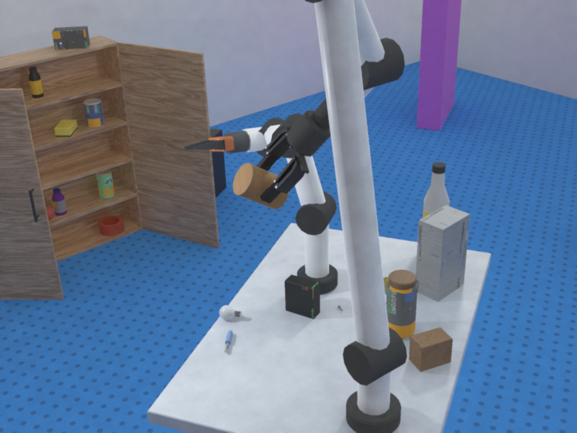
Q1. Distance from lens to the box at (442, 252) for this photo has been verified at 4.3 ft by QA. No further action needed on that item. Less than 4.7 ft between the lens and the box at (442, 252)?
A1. Yes.

